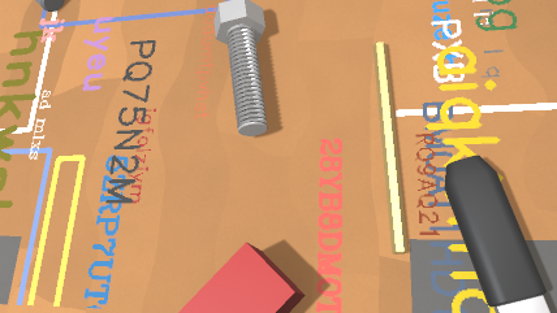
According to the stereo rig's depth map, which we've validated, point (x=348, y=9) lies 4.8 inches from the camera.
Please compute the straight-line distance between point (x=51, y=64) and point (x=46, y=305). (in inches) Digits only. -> 2.7
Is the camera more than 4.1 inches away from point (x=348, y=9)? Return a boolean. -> True
